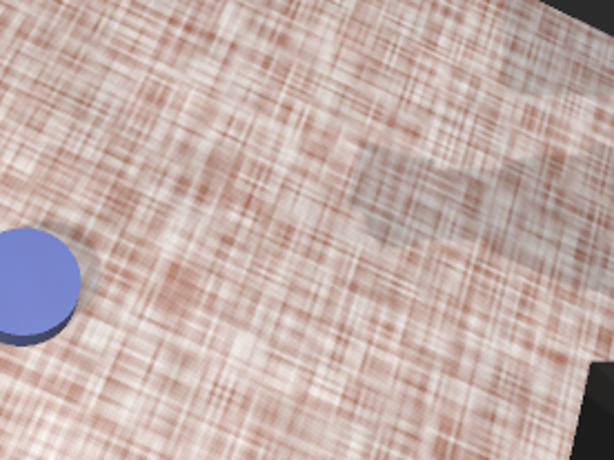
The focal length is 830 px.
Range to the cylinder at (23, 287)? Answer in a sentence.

Along the camera's viewing axis, the cylinder at (23, 287) is 0.344 metres out.

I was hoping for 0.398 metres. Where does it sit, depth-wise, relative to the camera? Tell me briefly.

The depth at the cylinder at (23, 287) is 0.344 metres.

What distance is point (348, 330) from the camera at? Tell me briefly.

The range from the camera to point (348, 330) is 0.411 metres.

